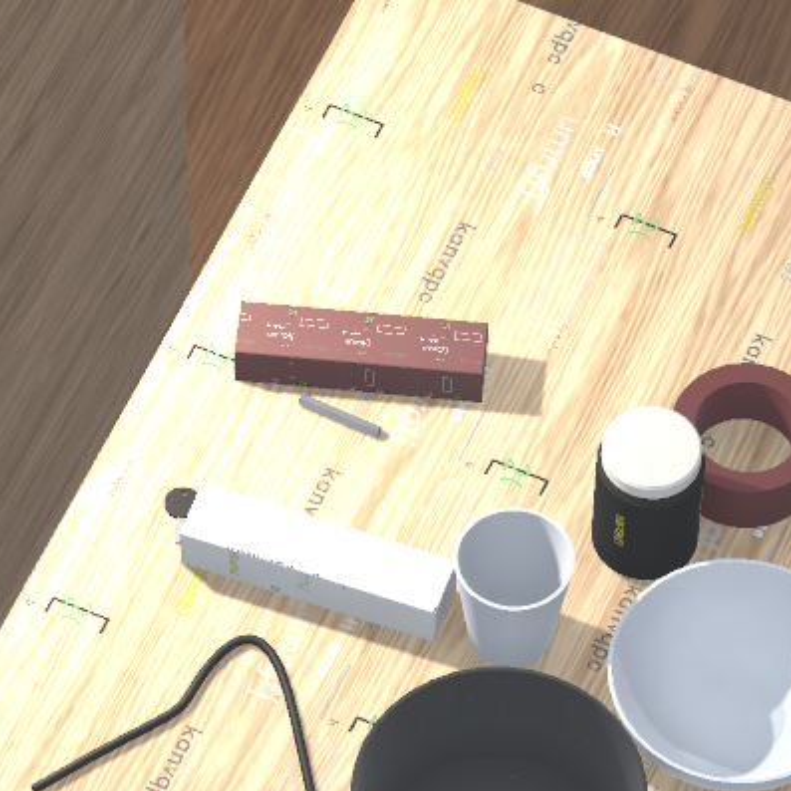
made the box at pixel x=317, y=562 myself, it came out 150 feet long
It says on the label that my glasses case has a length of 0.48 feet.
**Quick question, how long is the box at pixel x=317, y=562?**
About 0.6 feet, going by the photo. Is 150 feet a typo?

